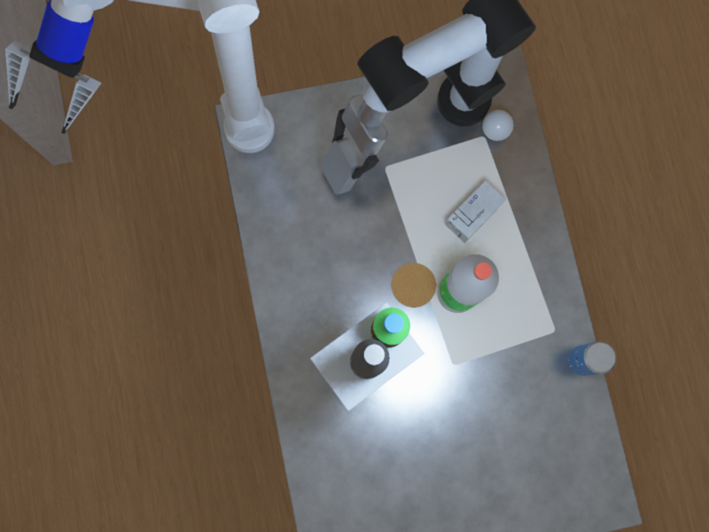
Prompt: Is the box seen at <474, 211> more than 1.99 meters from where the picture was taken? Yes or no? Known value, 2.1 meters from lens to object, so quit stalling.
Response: Yes

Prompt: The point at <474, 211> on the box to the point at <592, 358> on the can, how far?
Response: Straight line: 0.44 meters.

